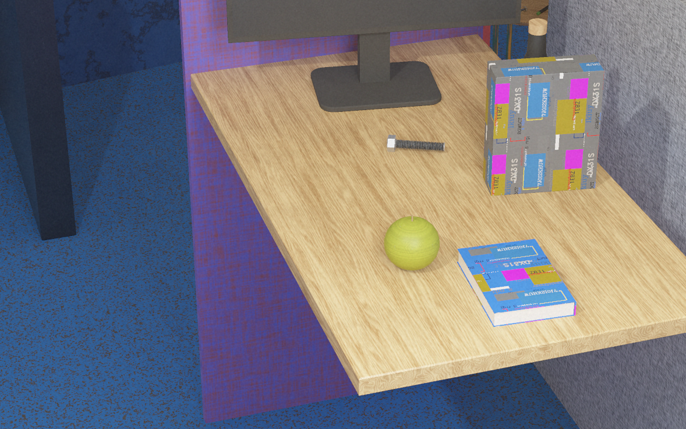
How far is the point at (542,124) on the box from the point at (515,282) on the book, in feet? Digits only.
1.1

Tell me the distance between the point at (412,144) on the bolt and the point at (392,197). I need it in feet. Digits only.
0.5

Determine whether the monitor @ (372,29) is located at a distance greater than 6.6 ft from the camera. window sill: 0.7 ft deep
yes

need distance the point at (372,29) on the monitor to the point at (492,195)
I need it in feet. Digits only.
1.5

